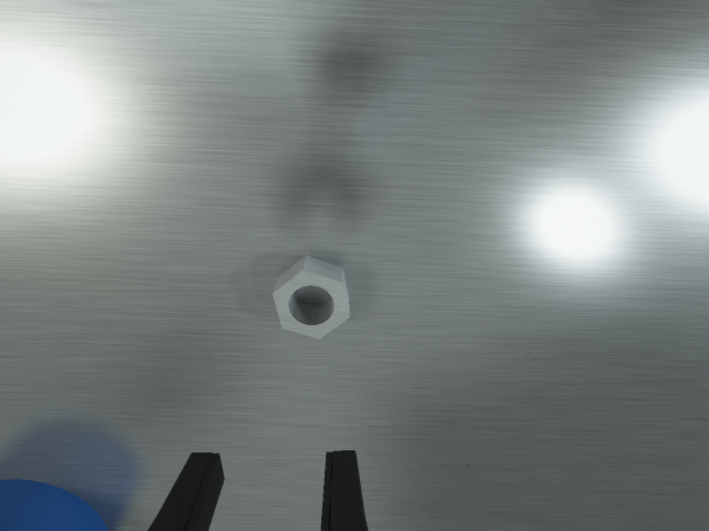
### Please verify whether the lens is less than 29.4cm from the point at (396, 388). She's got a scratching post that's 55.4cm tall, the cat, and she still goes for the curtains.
yes

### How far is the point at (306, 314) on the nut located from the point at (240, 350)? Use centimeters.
4.5cm

